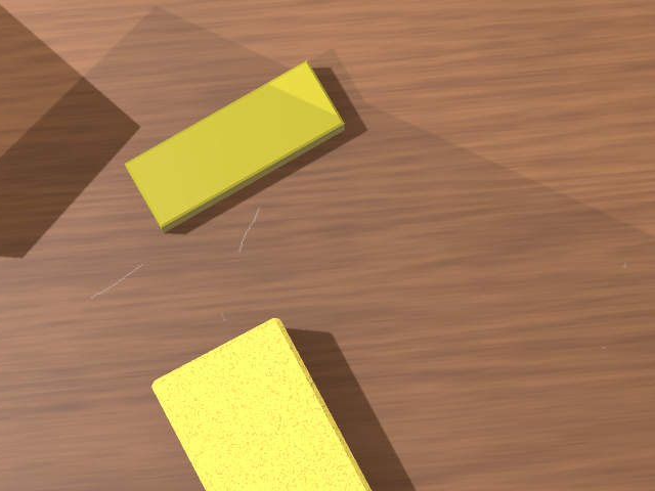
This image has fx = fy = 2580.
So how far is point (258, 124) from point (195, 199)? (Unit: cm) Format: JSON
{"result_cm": 4}
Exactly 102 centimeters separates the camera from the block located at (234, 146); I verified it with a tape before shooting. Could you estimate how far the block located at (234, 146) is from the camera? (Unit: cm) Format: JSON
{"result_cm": 102}
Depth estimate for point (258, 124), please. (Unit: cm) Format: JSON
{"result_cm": 102}
